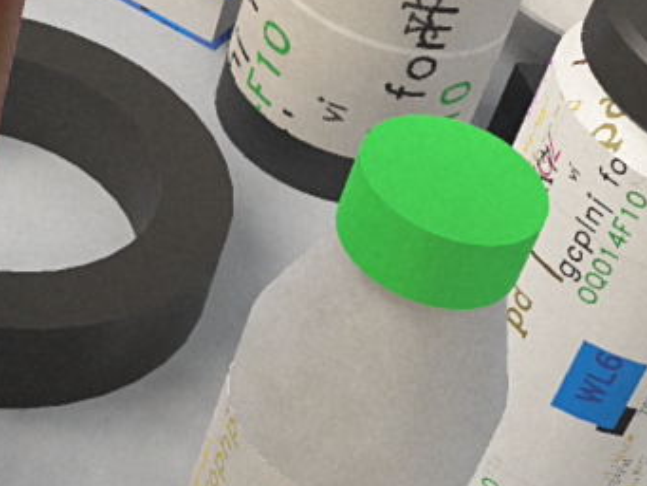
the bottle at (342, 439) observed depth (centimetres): 28.6
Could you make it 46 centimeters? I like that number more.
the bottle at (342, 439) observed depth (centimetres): 28.6
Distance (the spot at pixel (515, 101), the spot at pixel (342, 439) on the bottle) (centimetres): 22.9
